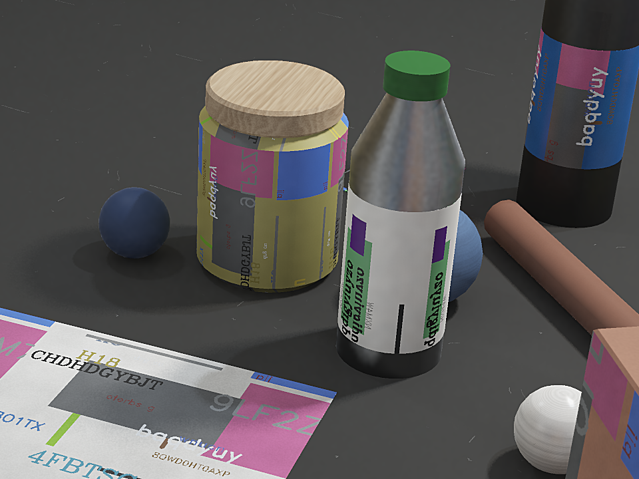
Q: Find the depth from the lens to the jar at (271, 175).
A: The jar at (271, 175) is at a depth of 70 cm.
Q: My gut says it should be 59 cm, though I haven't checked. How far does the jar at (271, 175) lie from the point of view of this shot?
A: The camera is separated from the jar at (271, 175) by 70 cm.
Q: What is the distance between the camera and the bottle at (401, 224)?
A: The bottle at (401, 224) has a depth from the camera of 63.4 cm.
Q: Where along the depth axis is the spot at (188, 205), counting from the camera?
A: The distance from the camera to the spot at (188, 205) is 82.5 cm.
